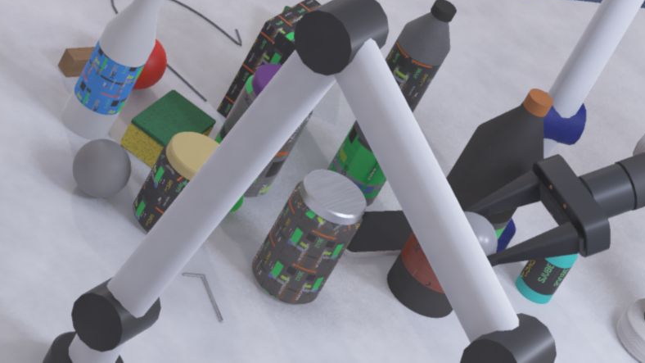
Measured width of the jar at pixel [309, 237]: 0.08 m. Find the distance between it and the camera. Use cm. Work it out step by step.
Real size = 8.0 cm (as stated)
Endpoints: (277, 217), (340, 255)
Apparent size = √((340 - 277)² + (255 - 217)²) = 74 px
Focal length ≈ 3110 px
Depth = focal length × real size / apparent size = 3110 × 8.0 / 74 = 336.2 cm
